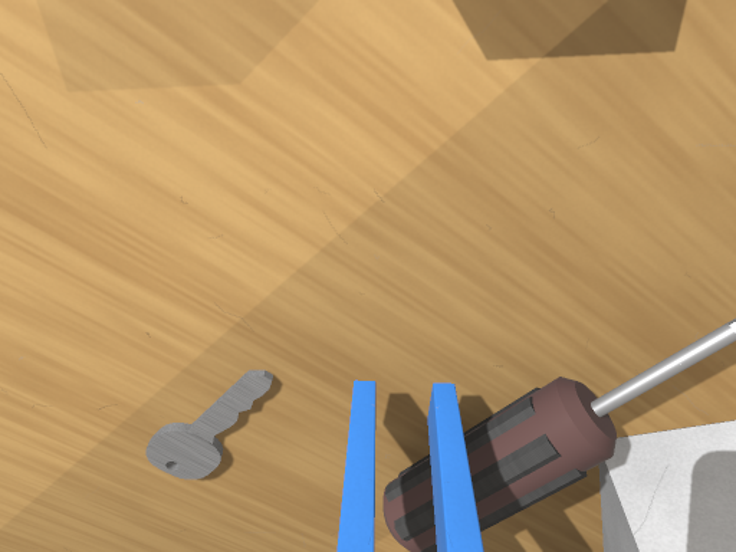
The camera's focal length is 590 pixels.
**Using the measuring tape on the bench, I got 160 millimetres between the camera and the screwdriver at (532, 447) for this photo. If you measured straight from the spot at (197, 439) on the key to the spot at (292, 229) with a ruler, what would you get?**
Straight line: 84 millimetres.

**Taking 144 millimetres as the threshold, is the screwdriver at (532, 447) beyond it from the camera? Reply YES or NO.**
YES.

